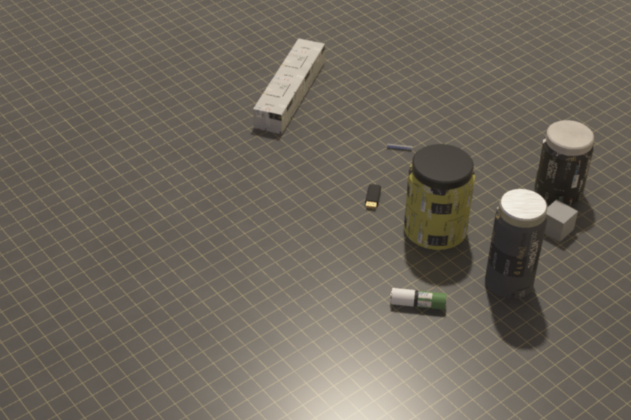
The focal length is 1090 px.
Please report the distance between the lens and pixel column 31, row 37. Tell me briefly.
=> Pixel column 31, row 37 has a depth from the camera of 1.86m.
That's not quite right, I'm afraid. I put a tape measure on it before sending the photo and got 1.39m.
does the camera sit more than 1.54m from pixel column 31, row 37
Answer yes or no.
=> No
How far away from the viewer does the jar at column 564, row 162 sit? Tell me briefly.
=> The z-distance from the camera to the jar at column 564, row 162 is 1.12m.
